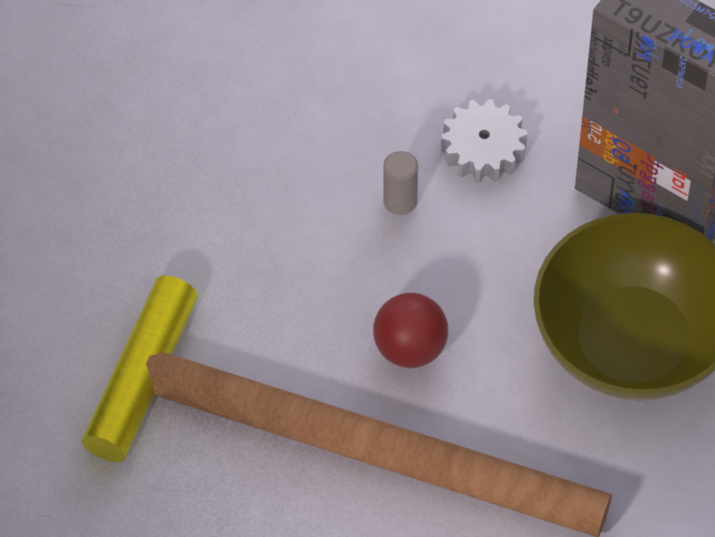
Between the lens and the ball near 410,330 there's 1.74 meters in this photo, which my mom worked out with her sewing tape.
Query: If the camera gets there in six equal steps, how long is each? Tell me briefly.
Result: That comes to 0.29 meters.
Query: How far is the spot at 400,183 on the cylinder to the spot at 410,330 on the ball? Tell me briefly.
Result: I get 0.11 meters.
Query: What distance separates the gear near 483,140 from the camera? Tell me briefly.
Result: Depth: 1.84 meters.
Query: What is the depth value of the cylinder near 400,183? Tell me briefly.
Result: The depth is 1.8 meters.
